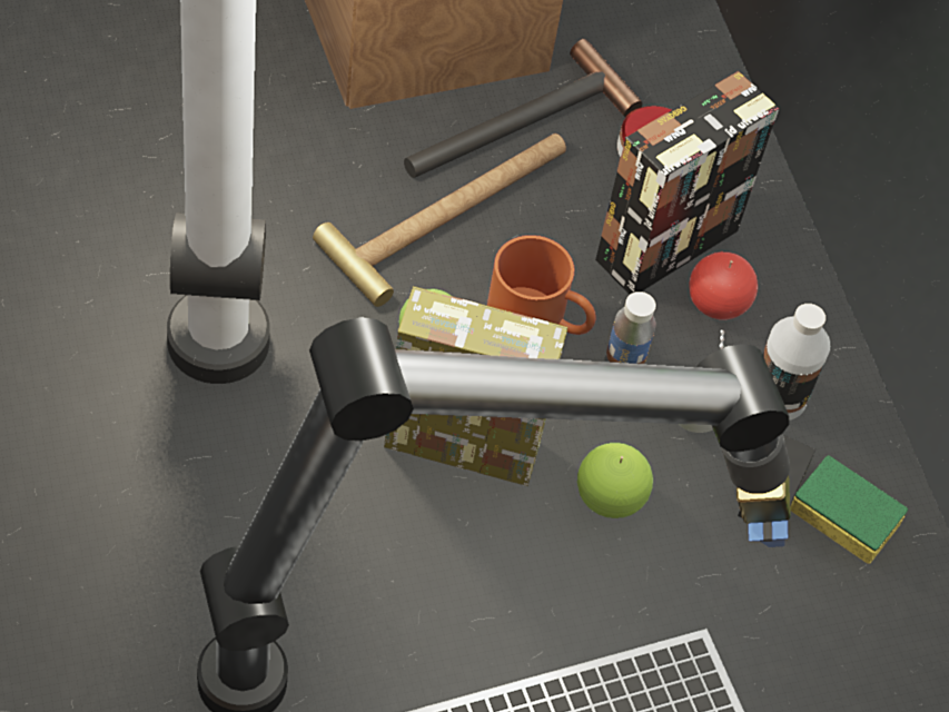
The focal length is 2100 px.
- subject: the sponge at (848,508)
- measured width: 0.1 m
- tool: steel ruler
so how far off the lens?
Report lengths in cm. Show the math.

Actual span = 10.0 cm (your figure)
Endpoints: (807, 481), (889, 537)
Apparent span = √((889 - 807)² + (537 - 481)²) = 99 px
Depth = focal length · actual span / apparent span = 2100 · 10.0 / 99 = 212.1 cm
